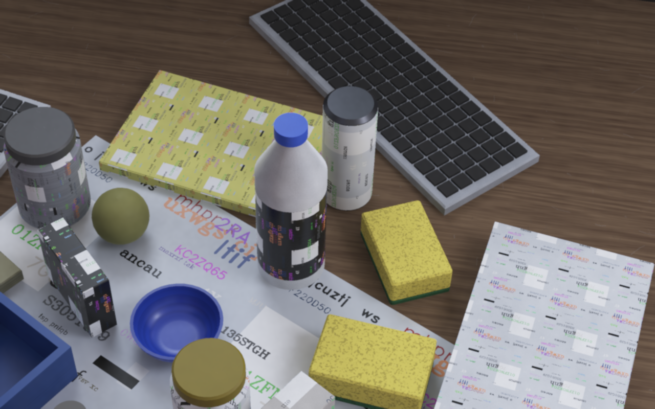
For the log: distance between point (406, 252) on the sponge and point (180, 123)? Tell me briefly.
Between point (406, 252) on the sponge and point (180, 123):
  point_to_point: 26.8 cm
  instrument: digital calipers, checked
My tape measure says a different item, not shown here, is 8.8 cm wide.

26.8 cm, going by the figure you gave.

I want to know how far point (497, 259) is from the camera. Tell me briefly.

Depth: 110.4 cm.

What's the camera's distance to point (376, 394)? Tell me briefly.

Depth: 102.1 cm.

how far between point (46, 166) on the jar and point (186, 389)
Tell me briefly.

Straight line: 26.1 cm.

